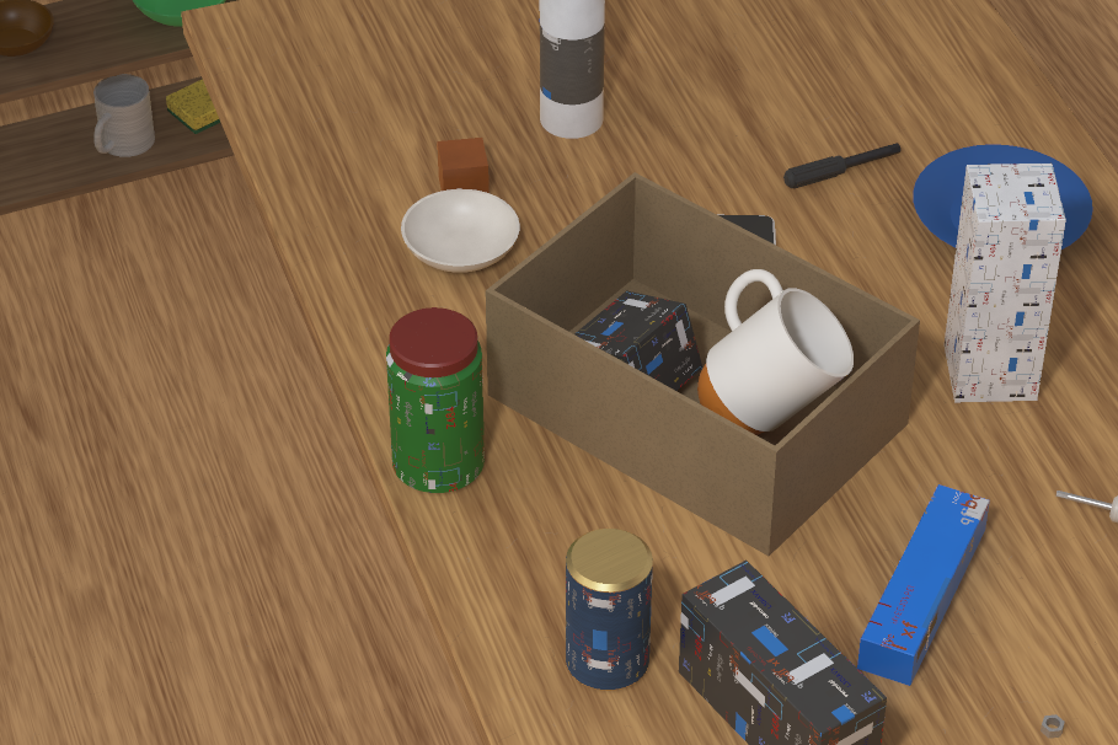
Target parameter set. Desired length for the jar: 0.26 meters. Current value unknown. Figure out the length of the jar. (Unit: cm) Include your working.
Depth: about 241.9 cm
Edge pixels: (432, 307), (438, 492)
Size in pixels = sqrt((438 - 432)^2 + (492 - 307)^2) = 185 px
Focal length: about 2960 px
True size = depth * size in pixels / focal length = 241.9 * 185 / 2960 = 15.1 cm
